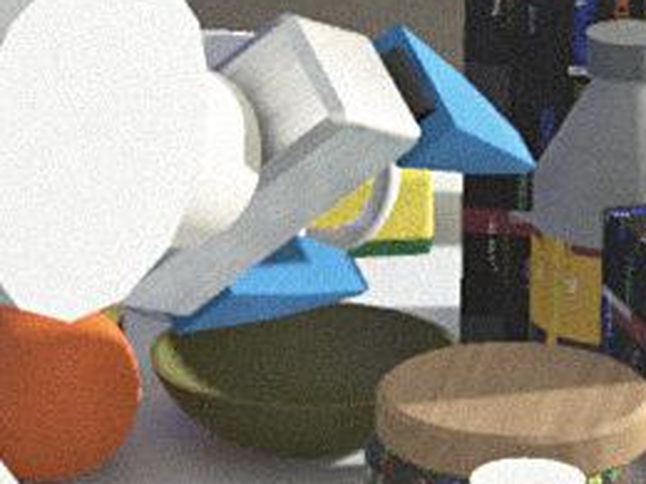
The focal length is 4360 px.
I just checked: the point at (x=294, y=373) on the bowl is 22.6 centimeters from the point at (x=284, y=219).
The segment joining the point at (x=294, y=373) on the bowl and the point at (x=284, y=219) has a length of 22.6 centimeters.
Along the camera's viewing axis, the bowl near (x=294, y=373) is 129.3 centimeters out.
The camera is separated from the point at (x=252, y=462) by 124.4 centimeters.
